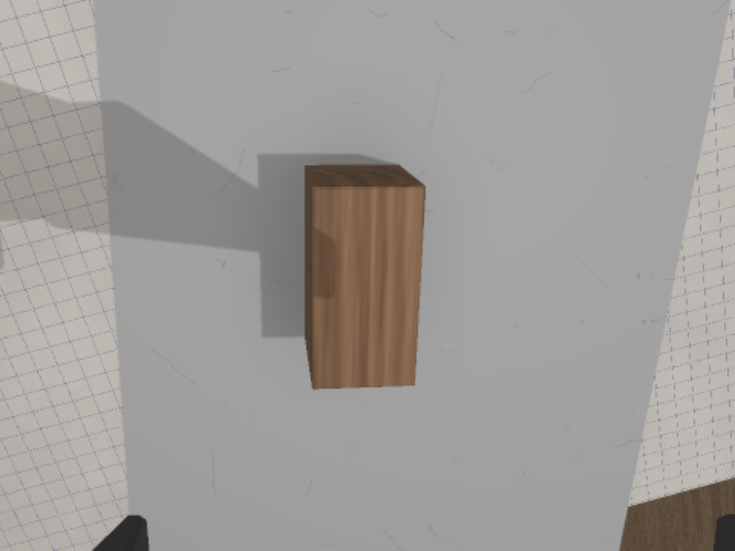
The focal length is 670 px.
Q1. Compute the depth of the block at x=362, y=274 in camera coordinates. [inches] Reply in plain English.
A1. The block at x=362, y=274 sits about 8.8 inches away.

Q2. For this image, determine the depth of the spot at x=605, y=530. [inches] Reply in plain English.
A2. The depth is 13.2 inches.

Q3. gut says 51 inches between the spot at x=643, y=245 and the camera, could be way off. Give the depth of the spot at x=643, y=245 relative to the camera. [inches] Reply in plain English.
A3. I'd say 11.4 inches.

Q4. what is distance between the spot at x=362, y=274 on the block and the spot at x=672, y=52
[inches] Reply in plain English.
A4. My estimate is 6 inches.

